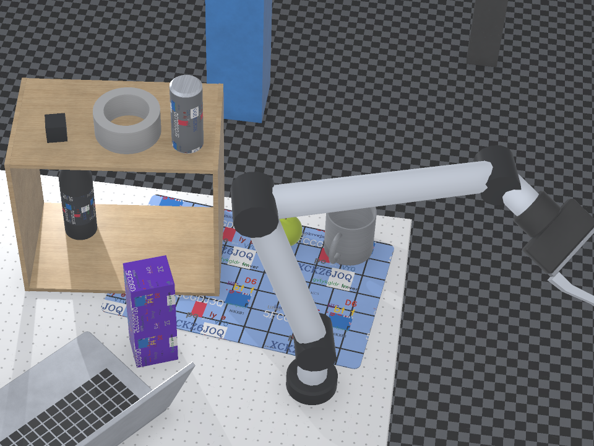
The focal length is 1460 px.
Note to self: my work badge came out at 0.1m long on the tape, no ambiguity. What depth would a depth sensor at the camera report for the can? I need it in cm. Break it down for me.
Real size ≈ 5.1 cm
Opposite edges: (170, 114), (202, 113)
Size in pixels = √((202 - 170)² + (114 - 113)²) = 32 px
Depth = focal length · real size / size in pixels = 1460 · 5.1 / 32 = 232.7 cm
